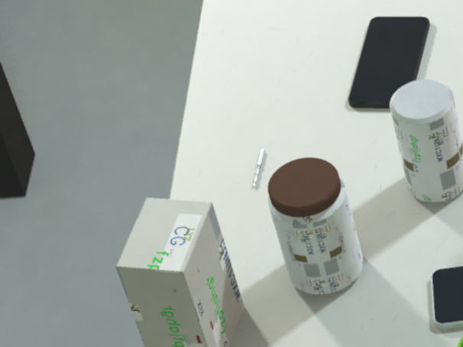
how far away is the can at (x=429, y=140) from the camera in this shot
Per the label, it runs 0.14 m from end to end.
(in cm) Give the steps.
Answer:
True span = 14.0 cm (from the question)
Opposite edges: (416, 80), (443, 200)
Span in the image = sqrt((443 - 416)^2 + (200 - 80)^2) = 123 px
Focal length: about 2360 px
Distance from the camera = focal length * true span / span in the image = 2360 * 14.0 / 123 = 268.6 cm
